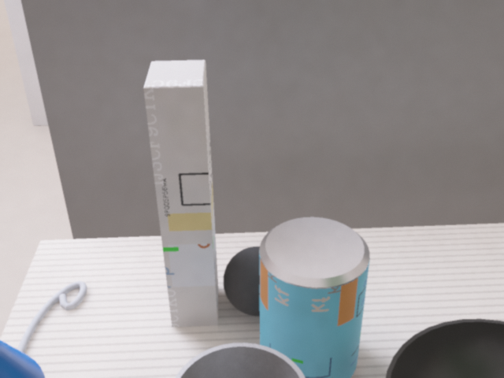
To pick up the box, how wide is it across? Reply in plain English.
Roughly 1.5 in.
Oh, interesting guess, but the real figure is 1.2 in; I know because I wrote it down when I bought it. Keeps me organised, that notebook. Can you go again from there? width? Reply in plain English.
The stated value is 1.2 in.
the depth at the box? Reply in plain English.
Depth: 12.7 in.
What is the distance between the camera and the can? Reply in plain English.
Depth: 11.5 in.
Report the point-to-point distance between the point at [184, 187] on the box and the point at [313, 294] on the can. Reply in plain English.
It comes to 3.6 in.
